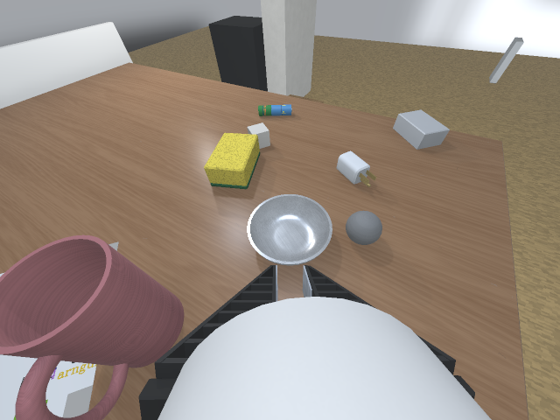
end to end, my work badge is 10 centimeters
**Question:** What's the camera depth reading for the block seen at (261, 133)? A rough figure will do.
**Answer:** 37 centimeters

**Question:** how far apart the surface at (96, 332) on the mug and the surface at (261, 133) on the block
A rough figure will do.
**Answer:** 33 centimeters

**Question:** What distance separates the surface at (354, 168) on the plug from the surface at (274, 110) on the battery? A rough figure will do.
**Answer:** 24 centimeters

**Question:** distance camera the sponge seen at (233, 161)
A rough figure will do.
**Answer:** 31 centimeters

